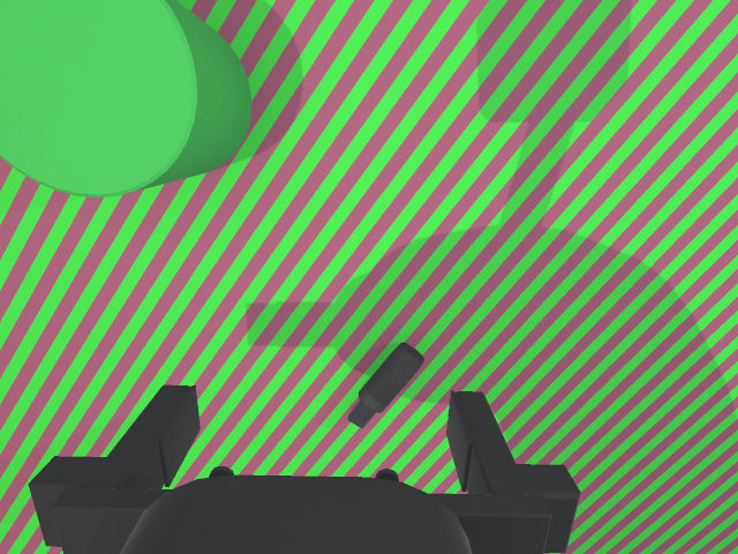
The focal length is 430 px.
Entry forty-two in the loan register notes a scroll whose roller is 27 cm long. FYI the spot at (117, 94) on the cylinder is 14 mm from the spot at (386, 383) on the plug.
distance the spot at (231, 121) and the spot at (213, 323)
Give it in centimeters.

9 cm.

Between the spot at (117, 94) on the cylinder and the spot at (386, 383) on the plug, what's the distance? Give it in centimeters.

Roughly 14 cm. The 14 mm figure must have the wrong number or unit.

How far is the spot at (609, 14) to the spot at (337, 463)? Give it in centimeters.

23 cm.

